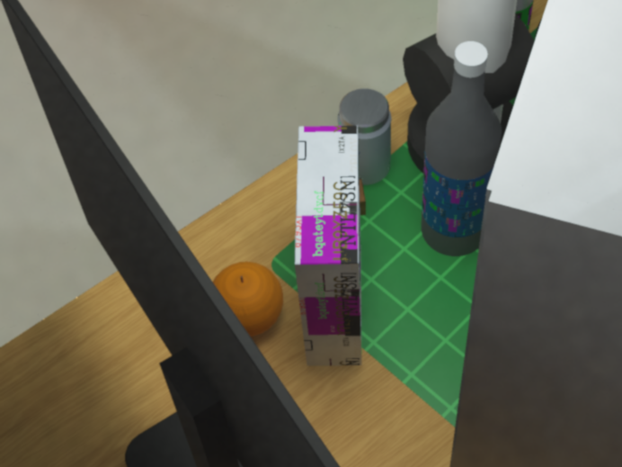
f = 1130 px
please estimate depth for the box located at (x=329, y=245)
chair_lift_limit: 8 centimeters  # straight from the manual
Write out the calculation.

Actual span: about 5.9 cm
Opposite edges: (295, 246), (359, 245)
Apparent span = sqrt((359 - 295)^2 + (246 - 245)^2) = 64 px
Depth = focal length * actual span / apparent span = 1130 * 5.9 / 64 = 104.2 cm
